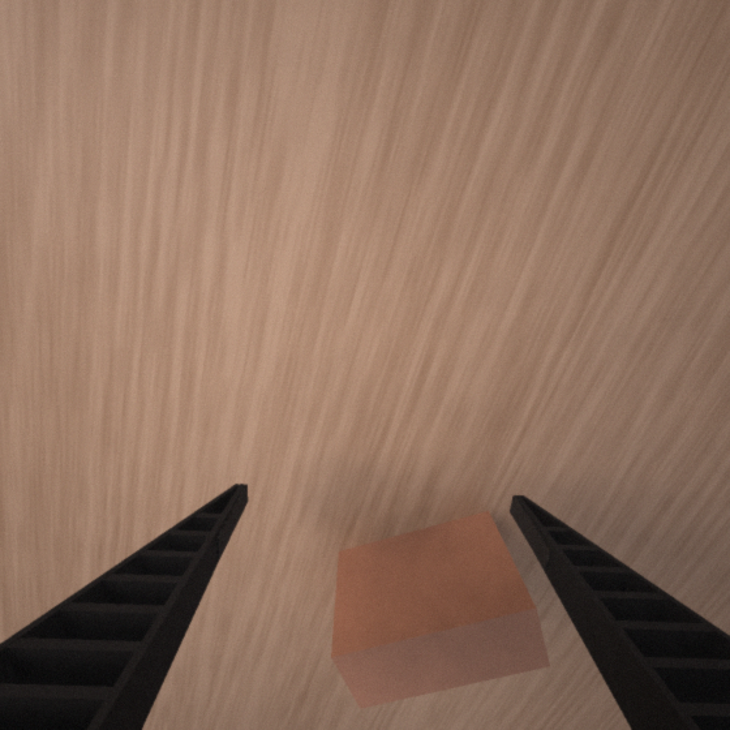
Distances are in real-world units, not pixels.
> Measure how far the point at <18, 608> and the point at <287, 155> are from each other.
Roughly 10 inches.
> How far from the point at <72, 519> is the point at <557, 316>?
Roughly 9 inches.
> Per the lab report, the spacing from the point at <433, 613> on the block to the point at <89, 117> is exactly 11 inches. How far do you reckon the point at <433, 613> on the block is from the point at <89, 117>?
11 inches.
